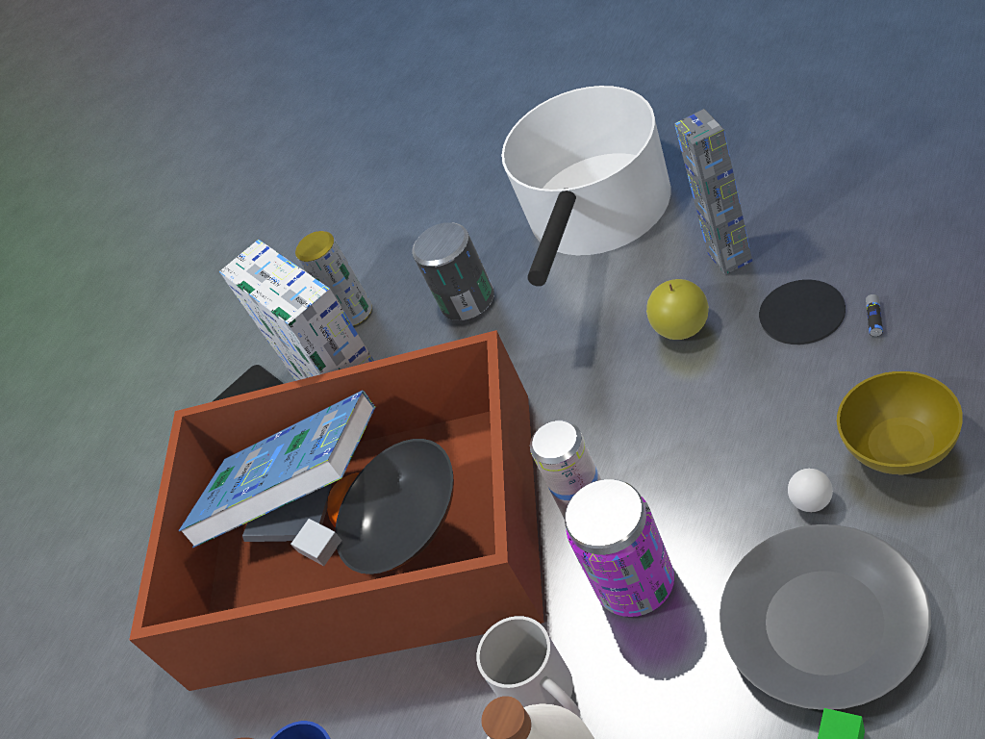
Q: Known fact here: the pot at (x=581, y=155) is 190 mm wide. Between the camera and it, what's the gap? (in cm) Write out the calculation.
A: Real size = 19.0 cm (given)
Endpoints: (518, 197), (664, 162)
Apparent size = sqrt((664 - 518)^2 + (197 - 162)^2) = 150 px
Focal length ≈ 1150 px
Distance = focal length * real size / apparent size = 1150 * 19.0 / 150 = 145.7 cm
